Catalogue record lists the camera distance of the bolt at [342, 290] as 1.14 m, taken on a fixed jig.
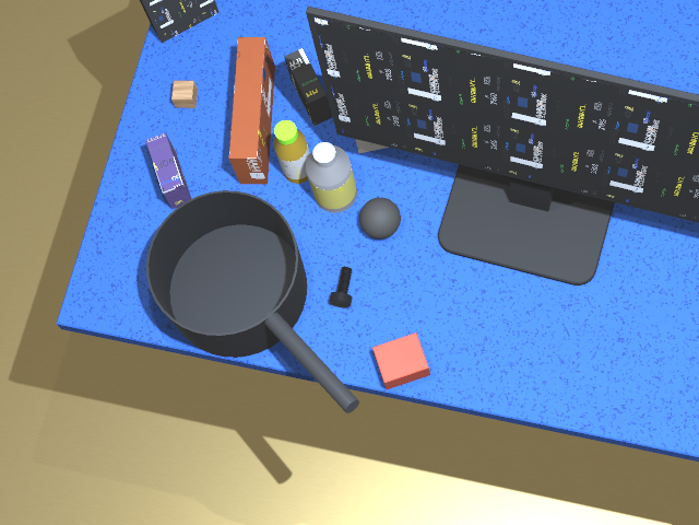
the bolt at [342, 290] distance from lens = 1.14 m.
